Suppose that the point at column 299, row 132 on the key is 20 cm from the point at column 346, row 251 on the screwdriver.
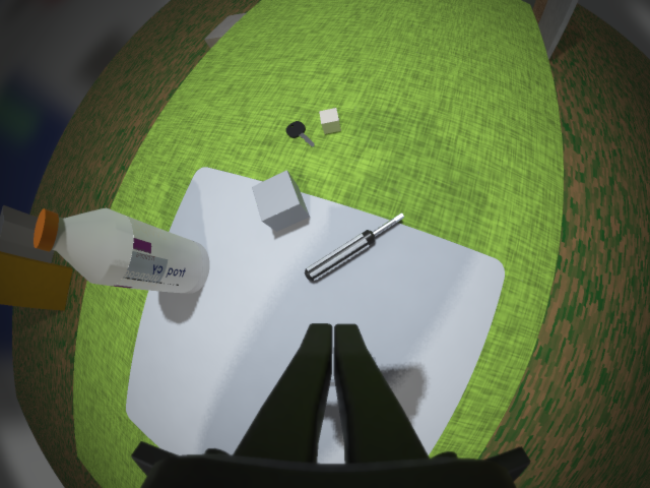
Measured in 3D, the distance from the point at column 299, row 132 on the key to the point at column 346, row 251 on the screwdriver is 20 cm.
